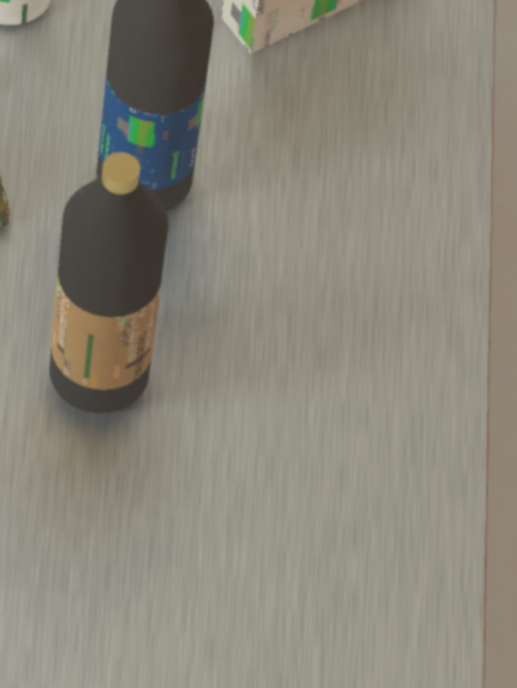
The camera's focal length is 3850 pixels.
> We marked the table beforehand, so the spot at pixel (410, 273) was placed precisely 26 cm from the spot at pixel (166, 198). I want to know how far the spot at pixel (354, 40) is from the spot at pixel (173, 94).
37 cm
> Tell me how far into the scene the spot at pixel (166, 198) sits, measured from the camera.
392 cm
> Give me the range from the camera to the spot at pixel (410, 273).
393 cm
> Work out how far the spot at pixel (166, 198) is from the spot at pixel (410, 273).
26 cm
